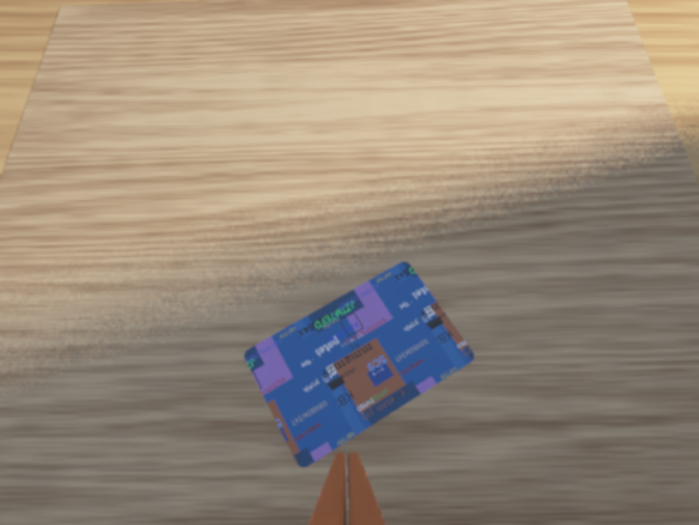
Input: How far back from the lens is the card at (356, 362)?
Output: 21 centimeters
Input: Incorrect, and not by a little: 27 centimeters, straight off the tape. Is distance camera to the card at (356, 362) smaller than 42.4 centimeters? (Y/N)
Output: Y
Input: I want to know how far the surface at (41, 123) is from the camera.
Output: 34.2 centimeters
